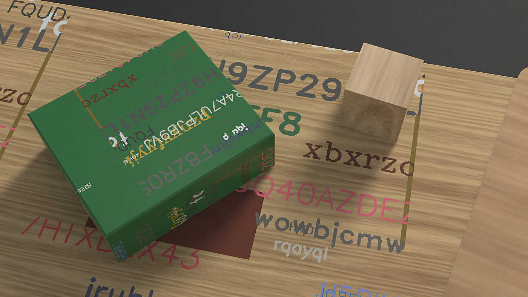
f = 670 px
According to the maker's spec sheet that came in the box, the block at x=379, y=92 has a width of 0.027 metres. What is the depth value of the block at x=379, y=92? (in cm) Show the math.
Actual span ≈ 2.7 cm (as stated)
Edge pixels: (347, 81), (410, 101)
Span in pixels = √((410 - 347)² + (101 - 81)²) = 66 px
Distance = focal length · actual span / span in pixels = 670 · 2.7 / 66 = 27.4 cm
